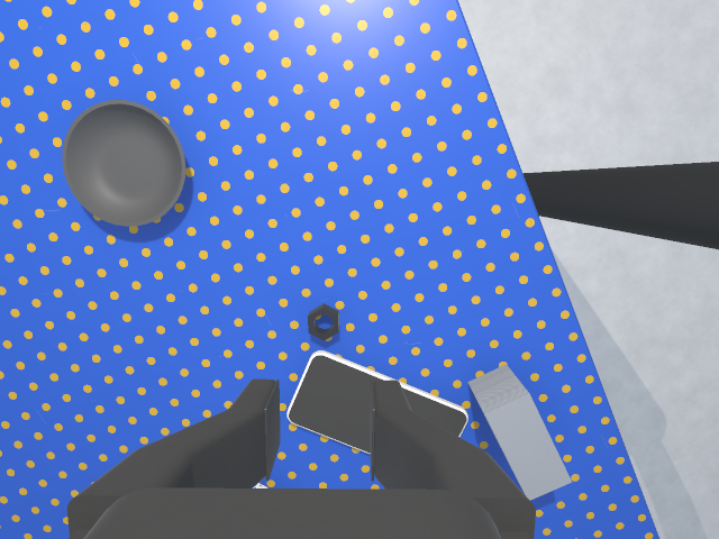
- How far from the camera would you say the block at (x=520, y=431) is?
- approximately 35.5 centimetres
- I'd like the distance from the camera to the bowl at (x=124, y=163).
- approximately 37.1 centimetres
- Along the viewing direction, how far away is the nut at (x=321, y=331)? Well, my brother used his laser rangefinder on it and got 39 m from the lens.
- That 39 m doesn't fit this picture. I'd estimate 39.2 centimetres.
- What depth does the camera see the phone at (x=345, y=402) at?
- approximately 40.4 centimetres
